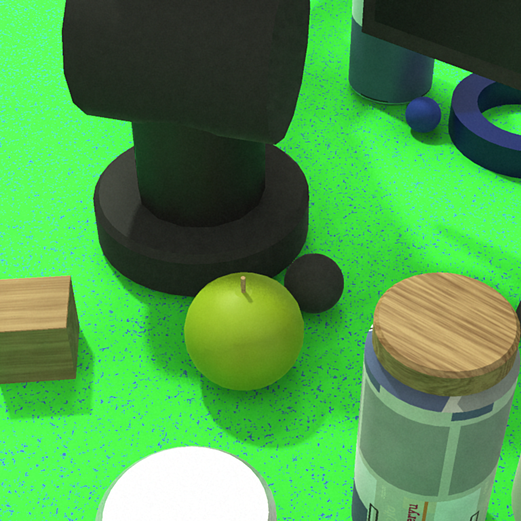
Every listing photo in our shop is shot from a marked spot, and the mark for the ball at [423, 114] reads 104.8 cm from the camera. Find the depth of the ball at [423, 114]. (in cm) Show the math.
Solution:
Distance = 104.8 cm (given)
So the depth is 104.8 cm.
